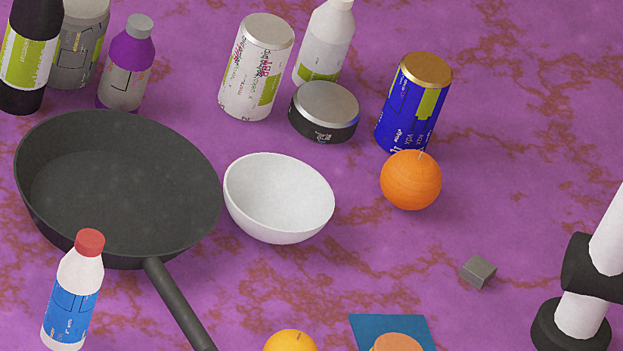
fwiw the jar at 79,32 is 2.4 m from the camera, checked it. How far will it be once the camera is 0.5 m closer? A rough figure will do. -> 1.9 m
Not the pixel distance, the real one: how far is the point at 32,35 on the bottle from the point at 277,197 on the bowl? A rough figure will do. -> ~0.3 m
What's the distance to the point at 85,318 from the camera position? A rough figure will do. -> ~2.2 m
